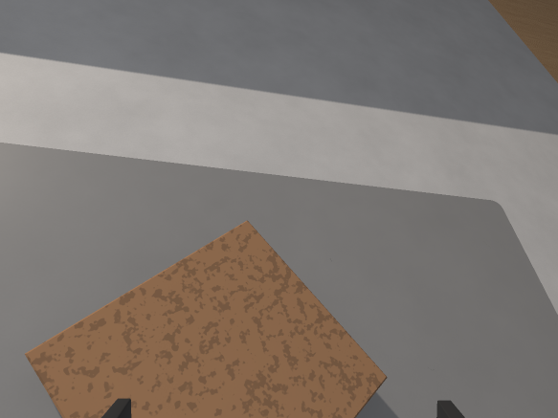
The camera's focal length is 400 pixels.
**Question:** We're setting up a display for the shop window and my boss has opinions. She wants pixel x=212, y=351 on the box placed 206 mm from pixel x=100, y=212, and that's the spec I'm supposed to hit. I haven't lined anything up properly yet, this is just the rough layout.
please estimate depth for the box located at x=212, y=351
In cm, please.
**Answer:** 18.1 cm

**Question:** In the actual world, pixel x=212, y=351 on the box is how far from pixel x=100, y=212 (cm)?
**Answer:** 10.5 cm

